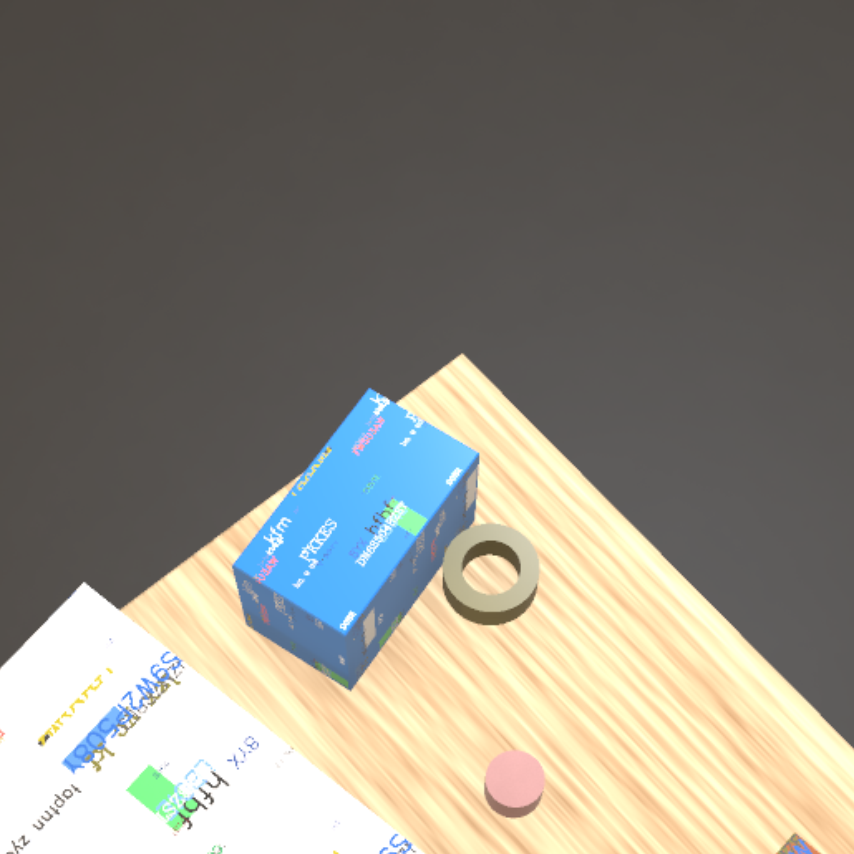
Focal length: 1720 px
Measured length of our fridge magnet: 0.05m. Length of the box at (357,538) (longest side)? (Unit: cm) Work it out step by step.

Depth ≈ 89.9 cm
Edge pixels: (279, 644), (436, 428)
Size in the image = √((436 - 279)² + (644 - 428)²) = 267 px
Actual size = depth × size in the image / focal length = 89.9 × 267 / 1720 = 14.0 cm
